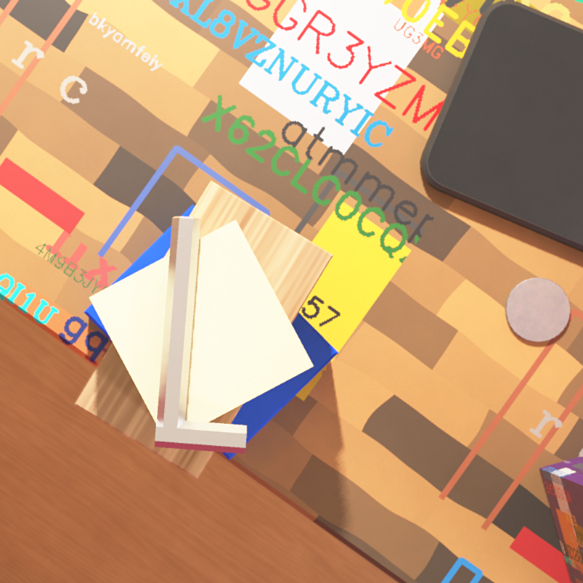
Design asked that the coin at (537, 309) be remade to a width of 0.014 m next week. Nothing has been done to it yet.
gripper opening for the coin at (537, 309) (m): 0.025
